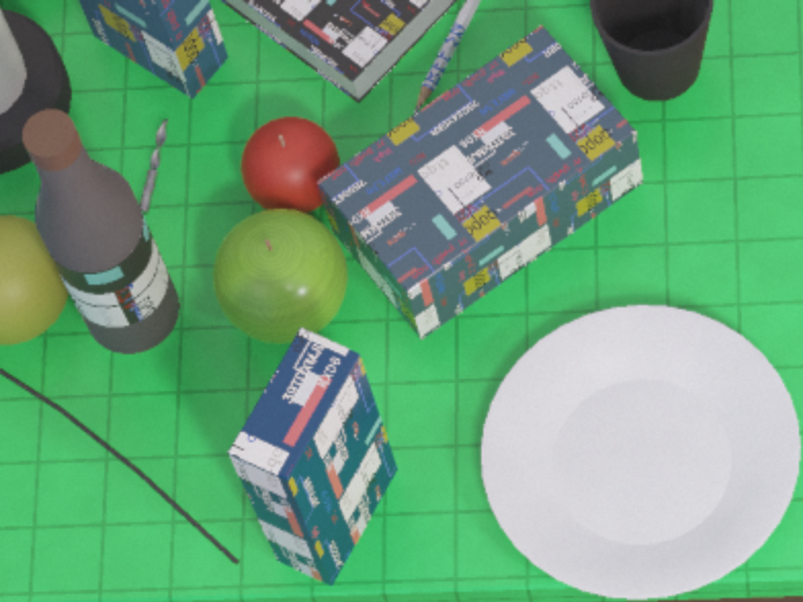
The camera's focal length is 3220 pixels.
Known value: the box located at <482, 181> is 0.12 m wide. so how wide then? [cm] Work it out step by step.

Physical span ≈ 12.0 cm (given)
There's nothing to calculate: the width is 12.0 cm.
